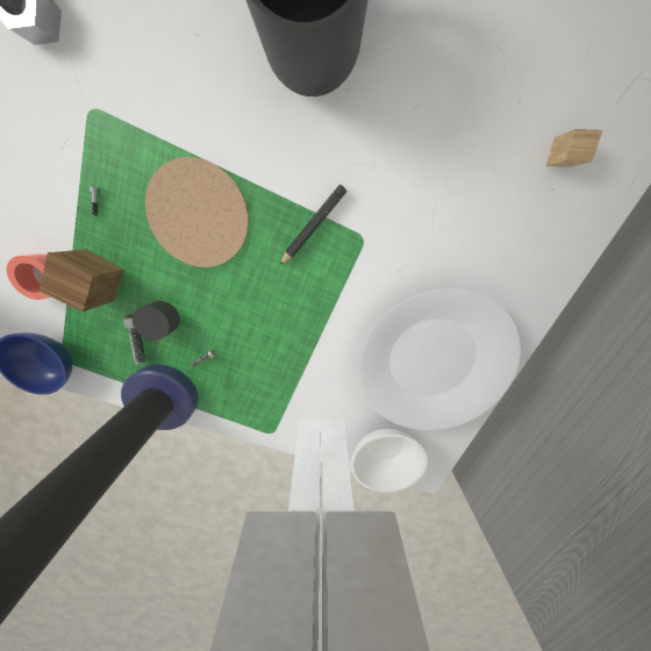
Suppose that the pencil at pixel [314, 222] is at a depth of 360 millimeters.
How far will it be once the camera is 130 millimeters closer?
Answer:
It works out to 230 millimeters.
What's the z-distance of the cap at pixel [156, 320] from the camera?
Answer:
It's 391 millimeters away.
